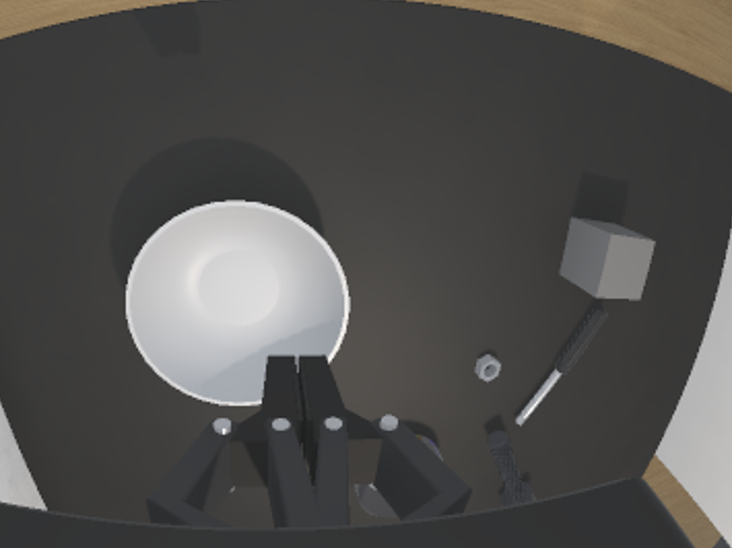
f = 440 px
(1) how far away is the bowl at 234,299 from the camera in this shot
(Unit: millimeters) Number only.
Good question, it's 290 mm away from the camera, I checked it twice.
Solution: 290
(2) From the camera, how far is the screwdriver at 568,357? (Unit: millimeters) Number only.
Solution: 368
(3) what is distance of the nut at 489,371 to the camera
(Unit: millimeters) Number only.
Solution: 361
